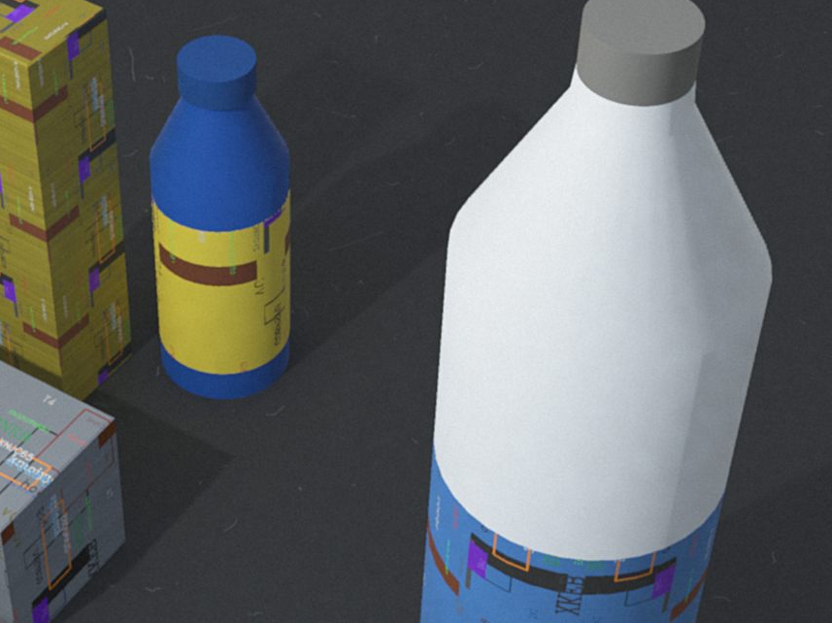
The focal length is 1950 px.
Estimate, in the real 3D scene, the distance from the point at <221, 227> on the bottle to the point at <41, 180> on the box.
around 7.4 cm
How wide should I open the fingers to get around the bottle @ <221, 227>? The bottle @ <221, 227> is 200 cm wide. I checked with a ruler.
I think there's been a mix-up: it looks like 5.4 cm, not 200 cm.
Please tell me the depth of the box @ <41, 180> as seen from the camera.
around 73 cm
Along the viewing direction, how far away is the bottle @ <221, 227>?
around 75.8 cm
